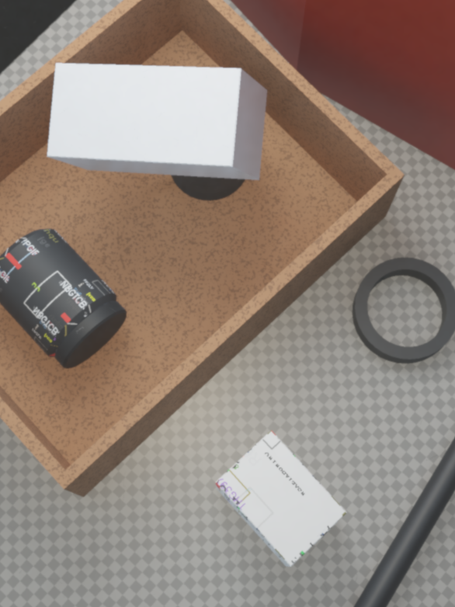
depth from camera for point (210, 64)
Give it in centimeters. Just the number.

109.3

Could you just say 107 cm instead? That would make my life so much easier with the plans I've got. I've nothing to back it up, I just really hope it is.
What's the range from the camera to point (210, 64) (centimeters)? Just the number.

109.3

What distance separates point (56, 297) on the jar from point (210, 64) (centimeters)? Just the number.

31.2

